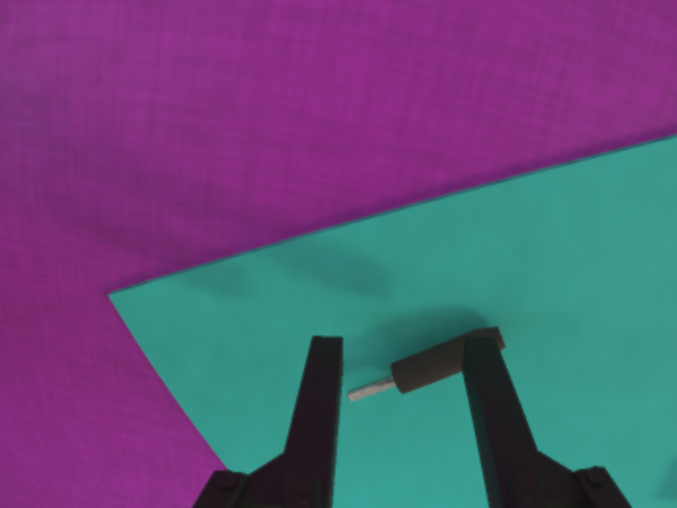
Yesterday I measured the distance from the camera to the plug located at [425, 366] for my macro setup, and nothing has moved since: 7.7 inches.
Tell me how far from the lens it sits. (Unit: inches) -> 7.7 inches
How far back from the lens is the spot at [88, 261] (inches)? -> 7.8 inches
